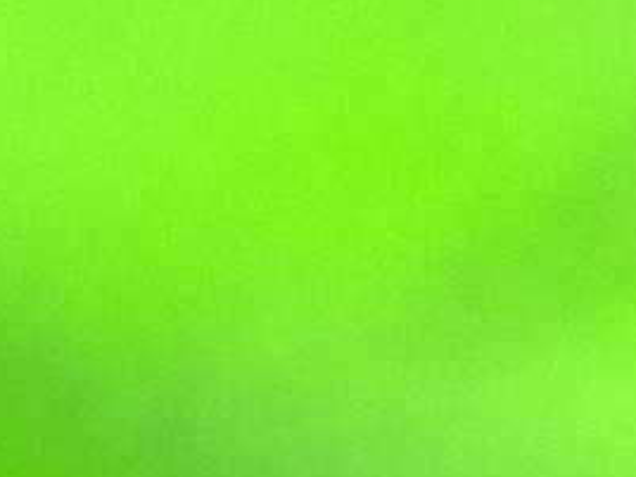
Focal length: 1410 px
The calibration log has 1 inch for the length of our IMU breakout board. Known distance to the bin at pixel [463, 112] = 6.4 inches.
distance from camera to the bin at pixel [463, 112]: 6.4 inches
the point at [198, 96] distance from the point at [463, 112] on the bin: 1.2 inches
